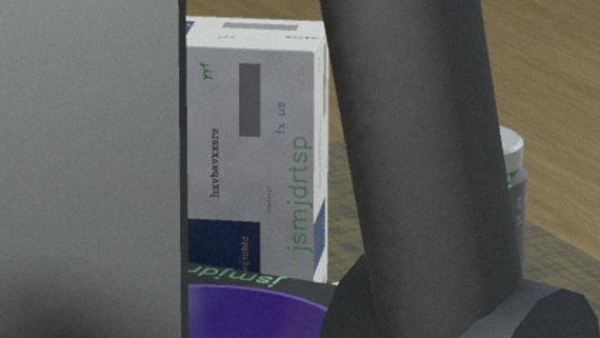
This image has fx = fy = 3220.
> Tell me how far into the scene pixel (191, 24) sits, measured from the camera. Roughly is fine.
About 1.8 m
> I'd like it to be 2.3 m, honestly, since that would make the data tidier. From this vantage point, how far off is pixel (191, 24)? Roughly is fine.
About 1.8 m
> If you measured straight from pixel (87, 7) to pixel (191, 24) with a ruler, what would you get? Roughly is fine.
About 0.5 m
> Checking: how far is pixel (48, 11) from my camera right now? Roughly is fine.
About 1.3 m
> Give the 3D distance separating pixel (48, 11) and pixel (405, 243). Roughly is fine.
About 0.2 m
